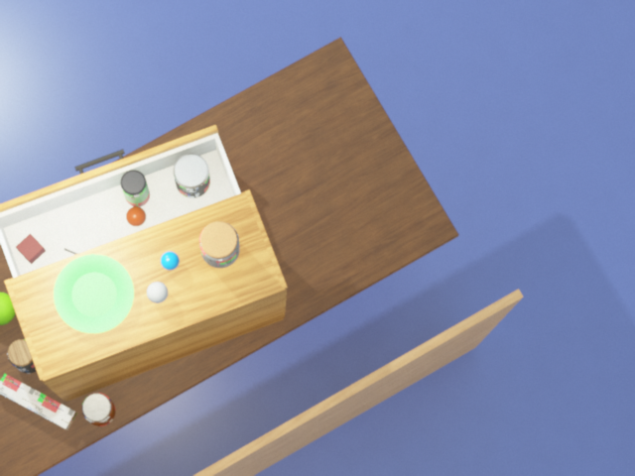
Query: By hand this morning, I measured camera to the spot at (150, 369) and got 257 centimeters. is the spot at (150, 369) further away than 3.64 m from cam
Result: No.
